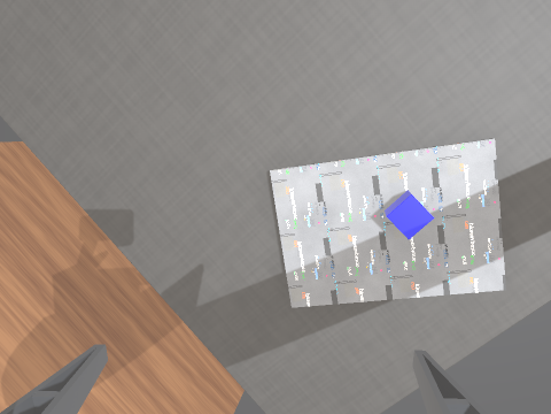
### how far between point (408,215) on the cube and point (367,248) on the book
Close to 6.1 cm.

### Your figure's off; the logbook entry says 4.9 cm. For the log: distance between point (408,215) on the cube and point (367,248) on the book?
It's 4.9 cm, as stated.

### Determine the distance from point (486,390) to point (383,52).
I get 97.2 cm.

